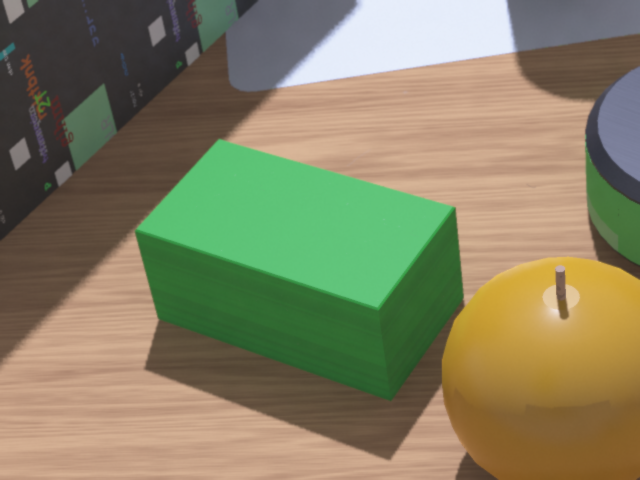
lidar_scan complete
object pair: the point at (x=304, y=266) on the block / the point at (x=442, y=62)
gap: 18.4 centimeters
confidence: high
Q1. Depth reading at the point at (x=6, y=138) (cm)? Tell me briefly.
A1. The depth of the point at (x=6, y=138) is 65.2 centimeters.

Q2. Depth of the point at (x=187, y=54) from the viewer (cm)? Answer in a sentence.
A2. Relative to the camera, the point at (x=187, y=54) sits at a depth of 73.7 centimeters.

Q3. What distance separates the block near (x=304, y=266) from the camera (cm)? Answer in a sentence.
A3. The camera sees the block near (x=304, y=266) at a depth of 56.8 centimeters.

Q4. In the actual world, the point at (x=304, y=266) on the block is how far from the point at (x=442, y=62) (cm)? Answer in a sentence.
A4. As the crow flies, the point at (x=304, y=266) on the block to the point at (x=442, y=62) is 18.4 centimeters.

